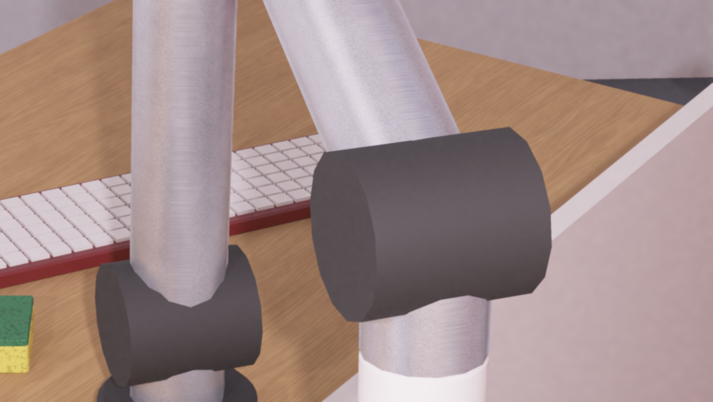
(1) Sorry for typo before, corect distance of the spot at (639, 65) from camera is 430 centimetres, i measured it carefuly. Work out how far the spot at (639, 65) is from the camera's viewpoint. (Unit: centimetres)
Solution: 430 centimetres
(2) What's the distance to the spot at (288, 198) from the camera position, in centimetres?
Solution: approximately 172.2 centimetres
